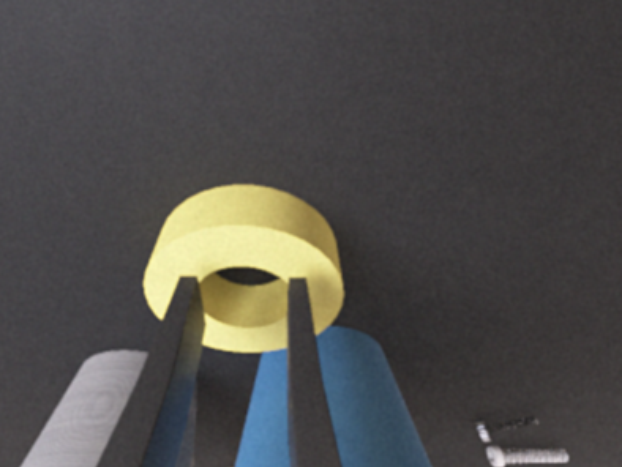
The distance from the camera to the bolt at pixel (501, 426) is 225 mm.
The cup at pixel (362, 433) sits 123 mm from the camera.
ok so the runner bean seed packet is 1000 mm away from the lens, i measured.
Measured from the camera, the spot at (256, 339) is 132 mm away.
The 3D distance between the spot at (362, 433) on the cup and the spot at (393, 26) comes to 120 mm.
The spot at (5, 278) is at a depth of 131 mm.
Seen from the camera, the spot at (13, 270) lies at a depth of 128 mm.
